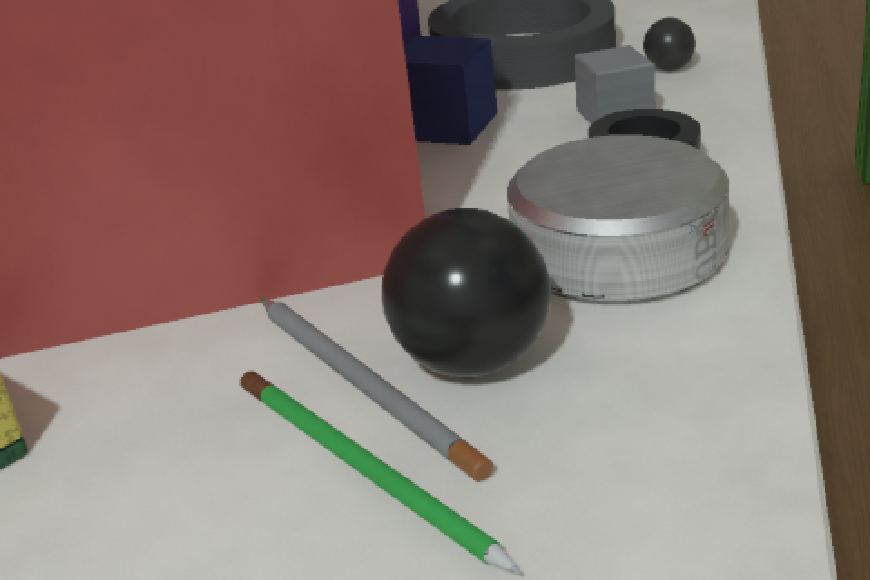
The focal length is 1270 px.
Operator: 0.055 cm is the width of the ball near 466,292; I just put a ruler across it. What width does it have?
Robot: That 0.055 cm doesn't fit this picture. I'd estimate 0.055 m.
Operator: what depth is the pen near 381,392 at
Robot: 0.417 m
